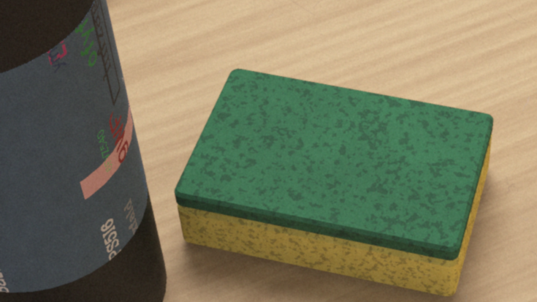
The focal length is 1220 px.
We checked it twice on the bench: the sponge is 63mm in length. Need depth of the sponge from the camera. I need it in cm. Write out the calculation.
True size = 6.3 cm, as given
Opposite edges: (194, 148), (477, 207)
Size in the image = sqrt((477 - 194)^2 + (207 - 148)^2) = 289 px
Distance from the camera = focal length * true size / size in the image = 1220 * 6.3 / 289 = 26.6 cm
